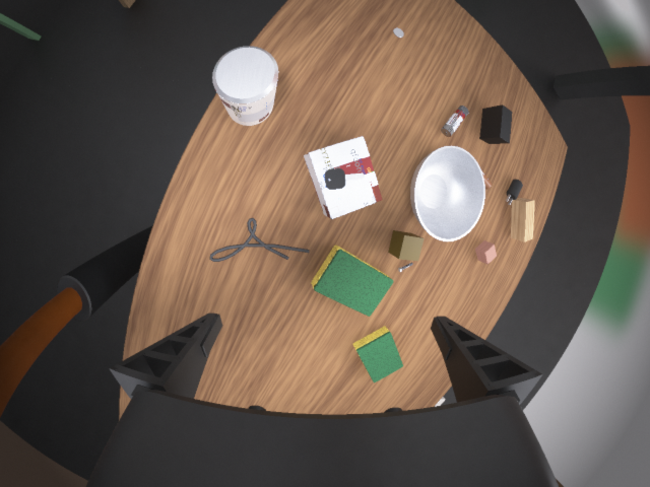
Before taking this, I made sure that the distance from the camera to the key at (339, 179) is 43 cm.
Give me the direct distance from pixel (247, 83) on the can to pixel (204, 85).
128 cm
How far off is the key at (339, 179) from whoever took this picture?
43 cm
